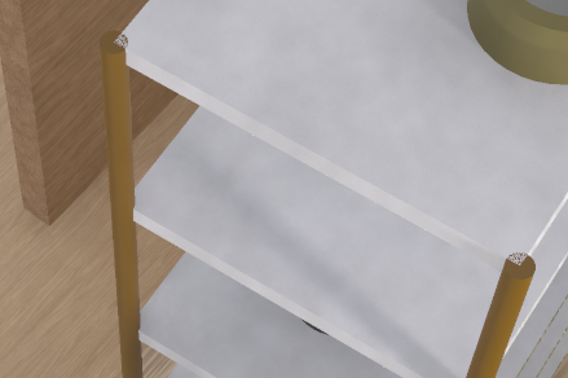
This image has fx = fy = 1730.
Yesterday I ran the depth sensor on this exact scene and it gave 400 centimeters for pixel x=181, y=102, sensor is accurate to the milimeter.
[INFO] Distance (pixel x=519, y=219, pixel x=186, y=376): 80 centimeters
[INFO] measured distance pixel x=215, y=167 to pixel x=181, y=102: 244 centimeters
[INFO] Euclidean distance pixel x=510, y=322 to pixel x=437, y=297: 21 centimeters
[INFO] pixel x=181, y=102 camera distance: 400 centimeters
